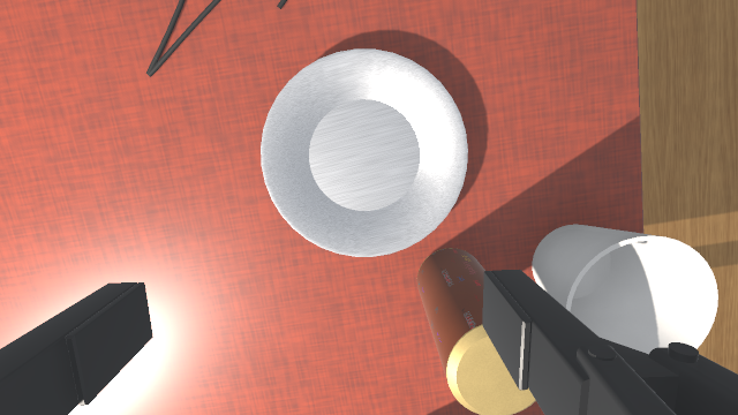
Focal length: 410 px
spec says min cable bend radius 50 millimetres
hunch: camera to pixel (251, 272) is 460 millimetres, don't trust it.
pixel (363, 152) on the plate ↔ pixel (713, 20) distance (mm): 1298
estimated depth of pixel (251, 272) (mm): 335
